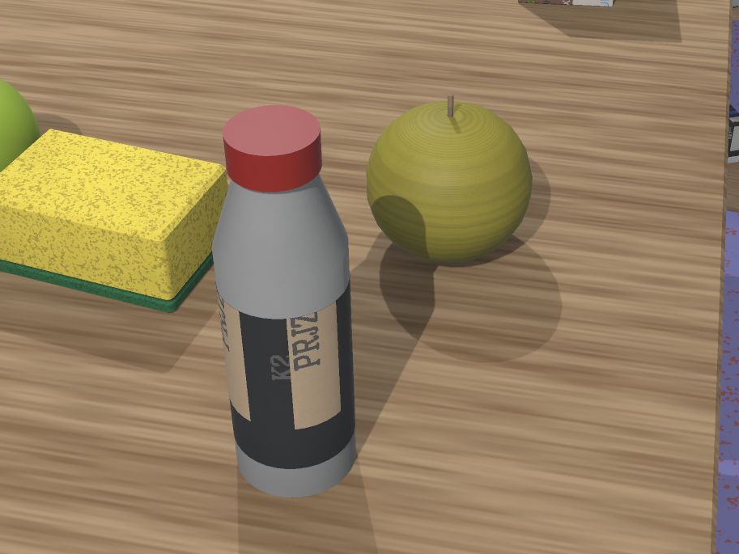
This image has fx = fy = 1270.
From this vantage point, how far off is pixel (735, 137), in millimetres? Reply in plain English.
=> It's roughly 1953 millimetres from the lens.
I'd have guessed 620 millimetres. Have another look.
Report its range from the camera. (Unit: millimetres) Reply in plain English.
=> I'd estimate 1953 millimetres.
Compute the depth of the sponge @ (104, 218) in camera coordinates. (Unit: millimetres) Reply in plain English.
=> Roughly 531 millimetres.
